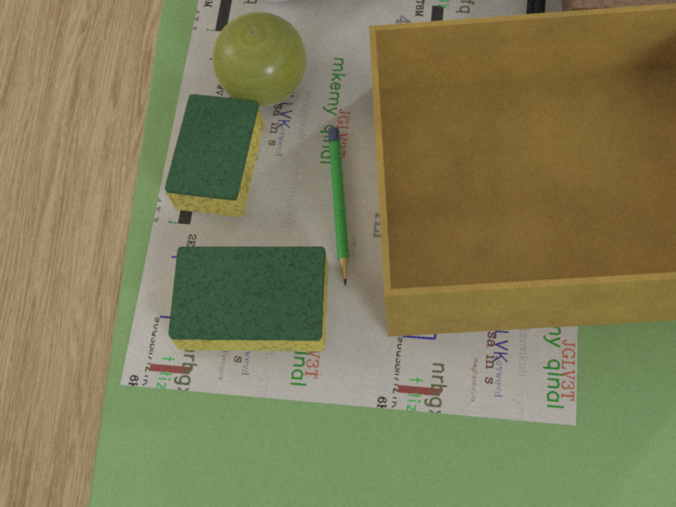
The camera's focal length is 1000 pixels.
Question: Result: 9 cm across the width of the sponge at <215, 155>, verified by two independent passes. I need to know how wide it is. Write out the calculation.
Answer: Actual span ≈ 9.0 cm, as given
So the width is 9.0 cm.
